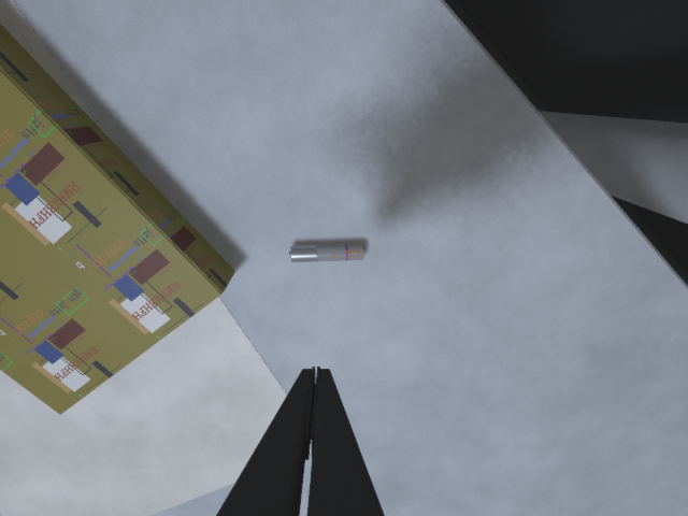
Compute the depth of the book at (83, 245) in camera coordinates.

approximately 216 millimetres

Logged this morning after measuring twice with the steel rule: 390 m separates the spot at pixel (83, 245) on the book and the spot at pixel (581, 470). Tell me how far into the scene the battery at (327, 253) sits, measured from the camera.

approximately 241 millimetres

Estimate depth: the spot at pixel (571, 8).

approximately 629 millimetres

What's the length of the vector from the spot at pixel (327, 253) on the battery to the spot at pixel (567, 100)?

approximately 911 millimetres

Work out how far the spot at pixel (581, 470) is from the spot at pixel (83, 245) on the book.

About 392 millimetres, going by the photo. Is 390 m a typo?

